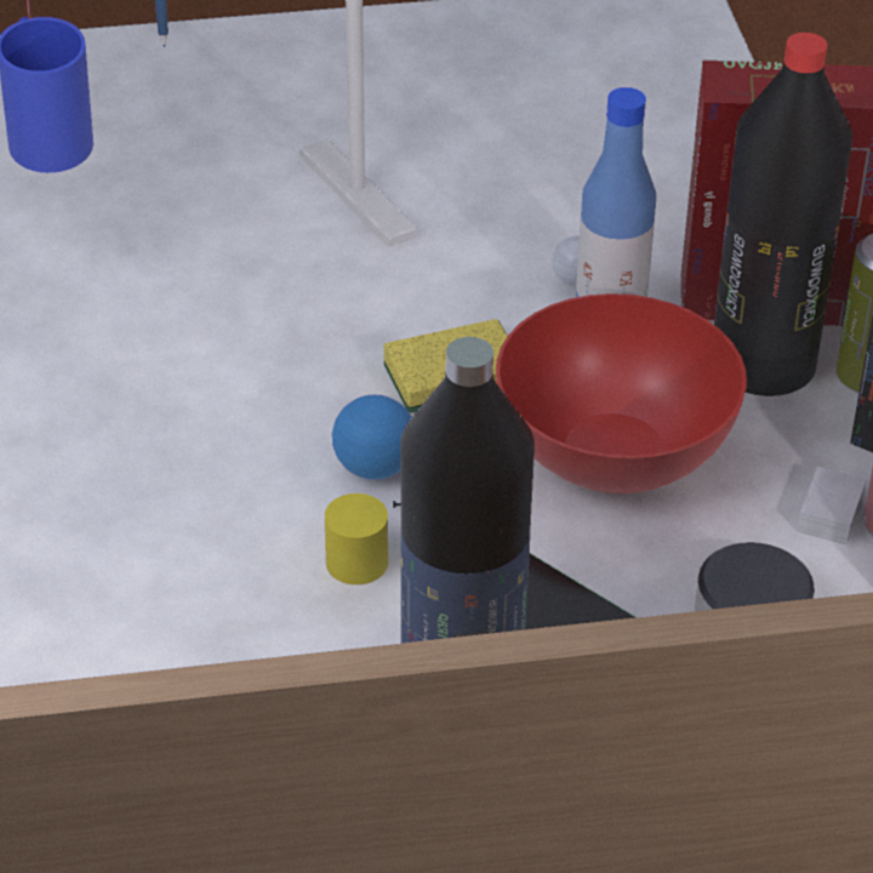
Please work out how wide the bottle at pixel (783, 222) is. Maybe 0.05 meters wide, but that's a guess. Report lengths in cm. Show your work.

Depth ≈ 180.4 cm
Endpoints: (728, 206), (840, 222)
Span in pixels = √((840 - 728)² + (222 - 206)²) = 113 px
Focal length ≈ 2330 px
Real span = depth · span in pixels / focal length = 180.4 · 113 / 2330 = 8.7 cm
